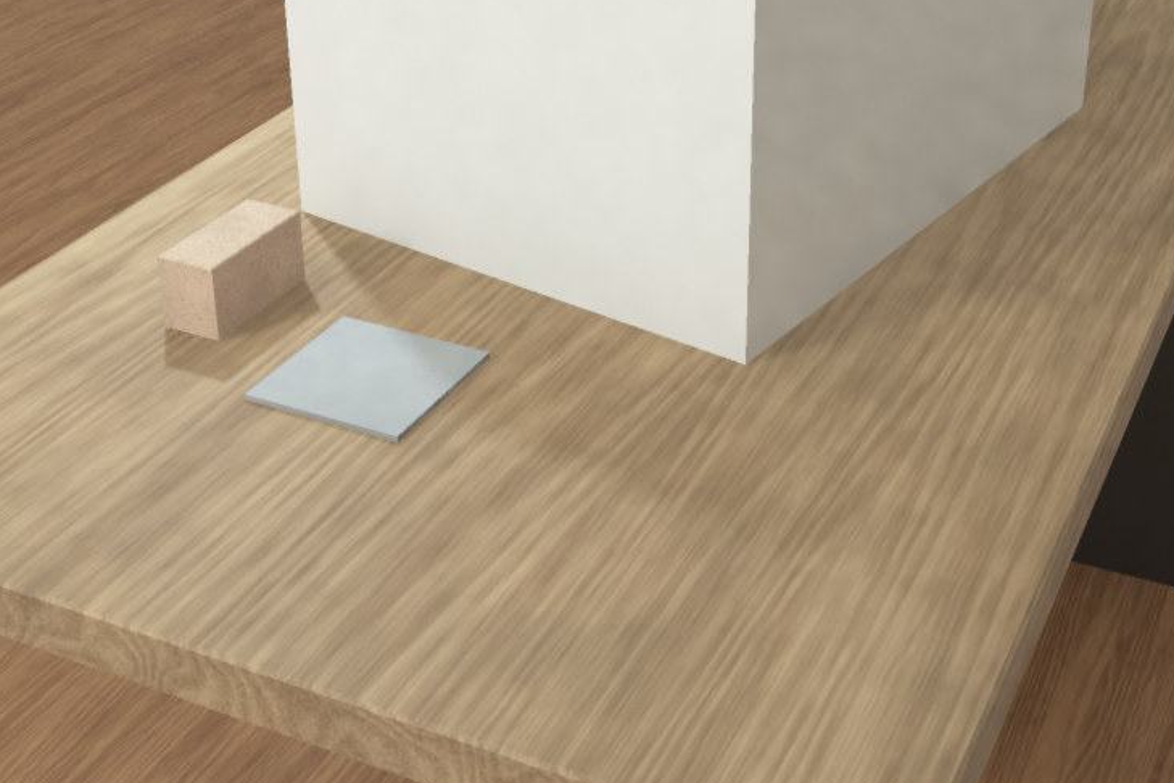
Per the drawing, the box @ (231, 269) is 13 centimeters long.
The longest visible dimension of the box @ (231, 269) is 13 centimeters.
